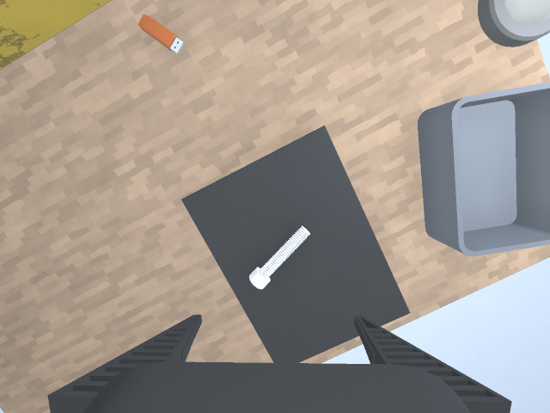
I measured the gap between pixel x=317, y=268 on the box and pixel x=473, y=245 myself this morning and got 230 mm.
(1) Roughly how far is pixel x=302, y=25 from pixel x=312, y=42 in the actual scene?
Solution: Approximately 27 mm.
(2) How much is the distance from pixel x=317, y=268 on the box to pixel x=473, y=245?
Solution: 230 mm.
